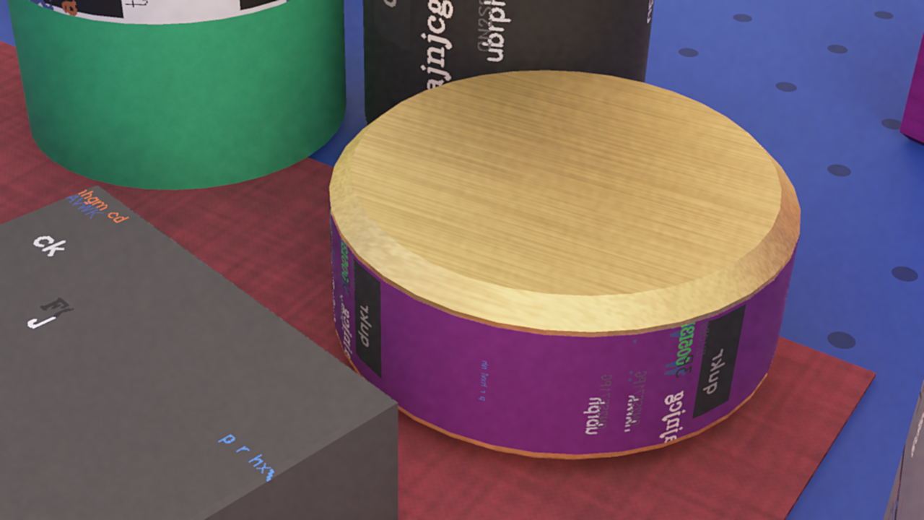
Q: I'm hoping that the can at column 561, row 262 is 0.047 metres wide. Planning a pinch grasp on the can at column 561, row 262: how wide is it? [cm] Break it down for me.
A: Distance ~ 23.5 cm
Opposite edges: (331, 254), (790, 275)
Span in pixels = sqrt((790 - 331)**2 + (275 - 254)**2) = 459 px
Focal length ~ 1350 px
Real span = distance * span in pixels / focal length = 23.5 * 459 / 1350 = 8.0 cm
